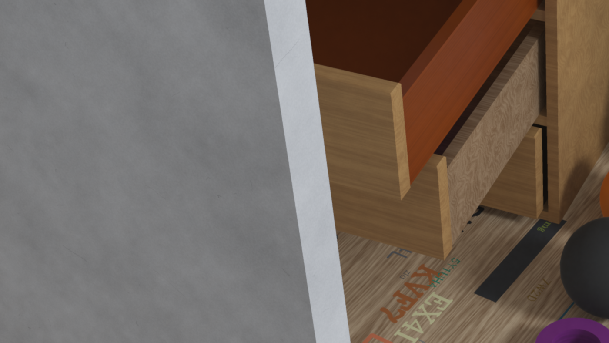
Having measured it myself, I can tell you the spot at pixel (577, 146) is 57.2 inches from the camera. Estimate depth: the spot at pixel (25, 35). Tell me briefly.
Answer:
It's 31.8 inches away.
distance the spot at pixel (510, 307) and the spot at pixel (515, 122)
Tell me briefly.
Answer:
I get 6.6 inches.
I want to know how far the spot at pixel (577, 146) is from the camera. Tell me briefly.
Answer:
From what you told me, 57.2 inches.
